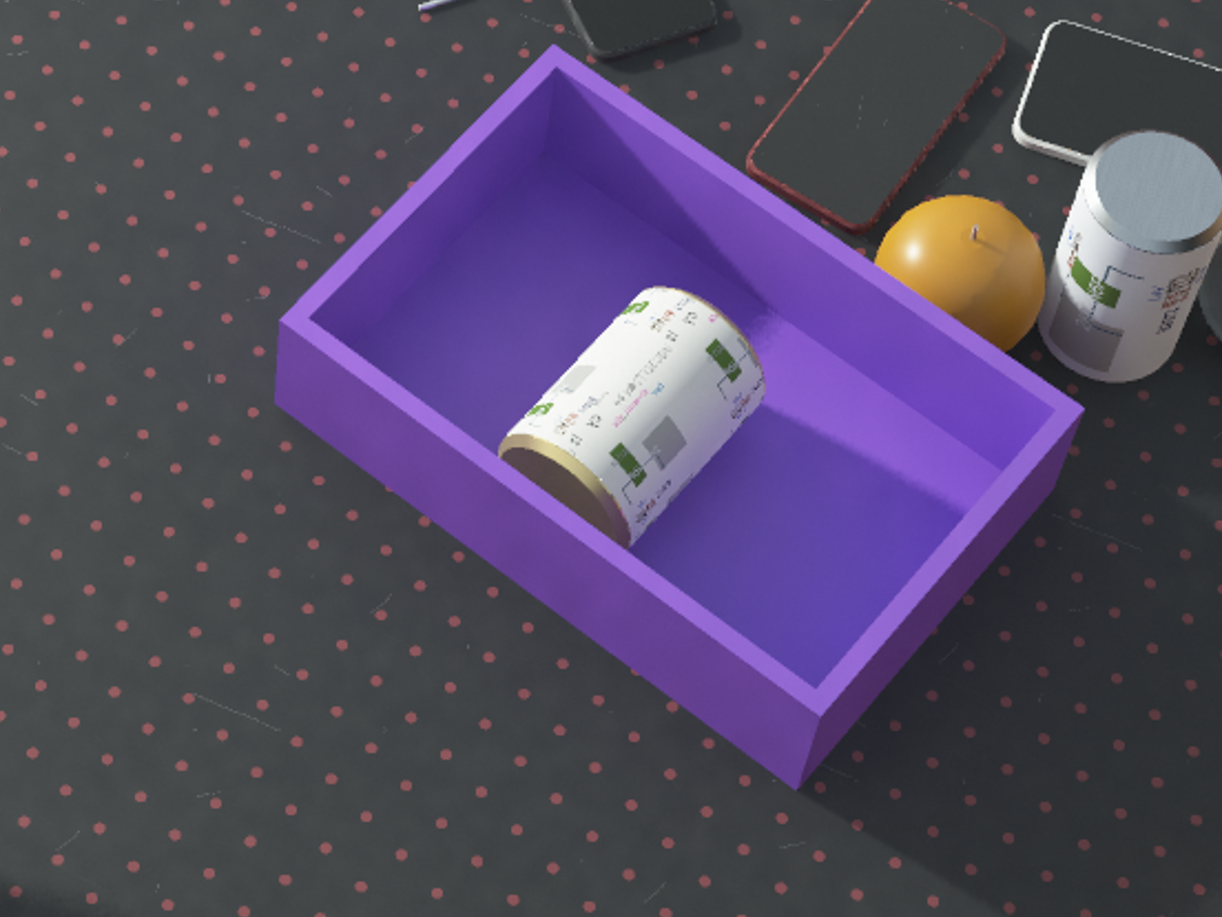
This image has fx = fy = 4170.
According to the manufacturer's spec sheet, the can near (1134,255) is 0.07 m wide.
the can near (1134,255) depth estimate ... 2.02 m
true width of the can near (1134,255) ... 0.07 m
